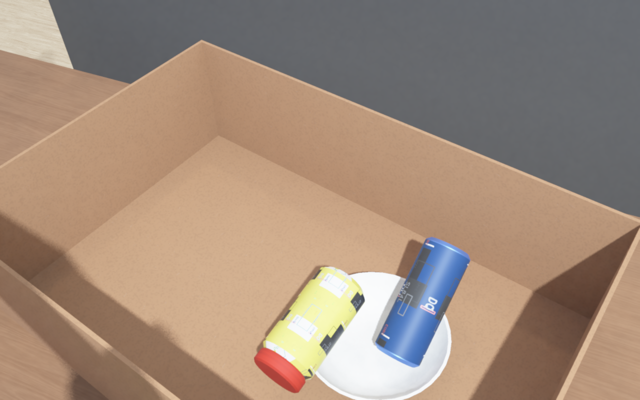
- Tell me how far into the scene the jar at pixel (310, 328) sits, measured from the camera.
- 0.594 m
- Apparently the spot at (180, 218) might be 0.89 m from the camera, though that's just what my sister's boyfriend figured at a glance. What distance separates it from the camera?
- 0.835 m
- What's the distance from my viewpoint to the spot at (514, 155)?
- 1.157 m
